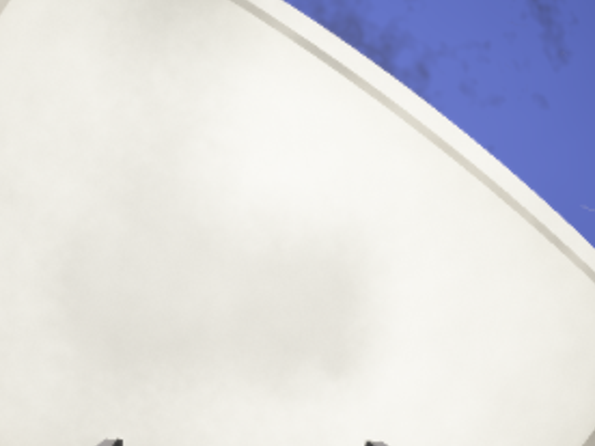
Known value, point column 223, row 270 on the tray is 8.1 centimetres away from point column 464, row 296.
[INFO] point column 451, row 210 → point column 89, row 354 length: 13 centimetres
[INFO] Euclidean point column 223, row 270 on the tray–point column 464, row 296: 8.1 centimetres
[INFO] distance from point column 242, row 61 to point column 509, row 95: 9.2 centimetres
